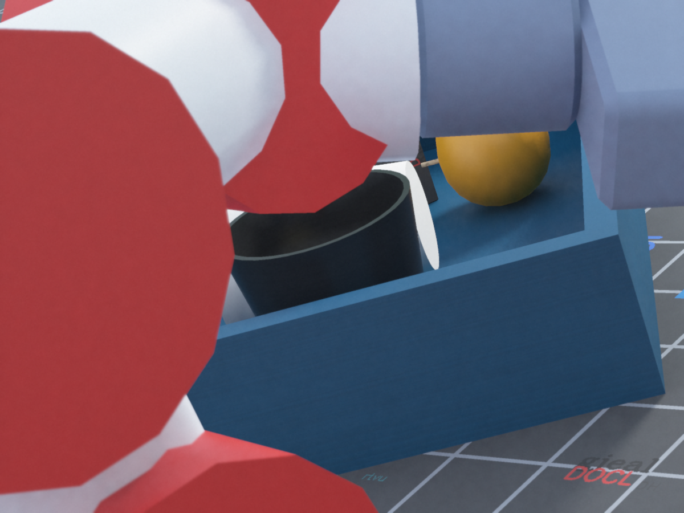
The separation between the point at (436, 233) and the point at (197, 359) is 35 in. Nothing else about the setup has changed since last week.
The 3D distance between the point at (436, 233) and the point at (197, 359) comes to 35 in.
